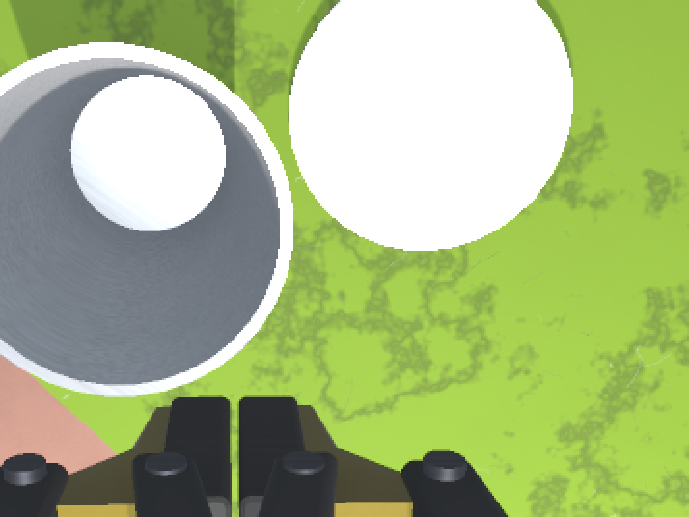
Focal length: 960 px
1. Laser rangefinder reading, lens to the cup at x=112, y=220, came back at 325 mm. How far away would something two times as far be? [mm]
650 mm
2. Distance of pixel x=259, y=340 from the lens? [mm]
Approx. 347 mm
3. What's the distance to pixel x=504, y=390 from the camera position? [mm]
Approx. 364 mm
